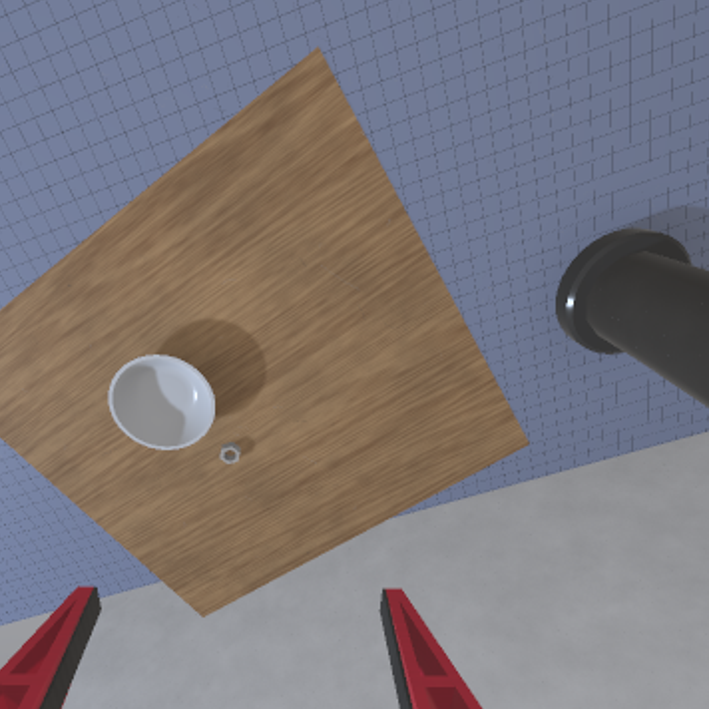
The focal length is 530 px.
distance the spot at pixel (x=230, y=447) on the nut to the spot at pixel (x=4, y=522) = 23.2 centimetres
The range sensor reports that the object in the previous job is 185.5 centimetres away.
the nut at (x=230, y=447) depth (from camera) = 43.2 centimetres
